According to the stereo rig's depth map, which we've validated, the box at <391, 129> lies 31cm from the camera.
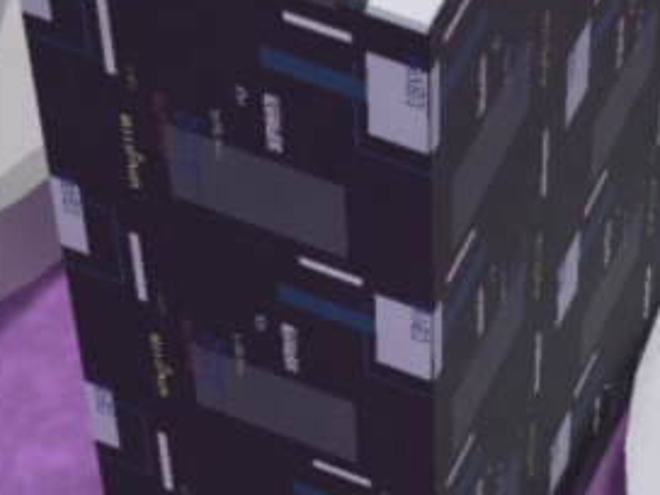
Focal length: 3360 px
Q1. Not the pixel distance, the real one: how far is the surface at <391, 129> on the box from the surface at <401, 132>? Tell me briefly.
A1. 0.1cm

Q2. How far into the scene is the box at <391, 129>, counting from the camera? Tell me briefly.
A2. Depth: 31cm.

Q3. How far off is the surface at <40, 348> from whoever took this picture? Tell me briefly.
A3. 46.5cm from the camera.

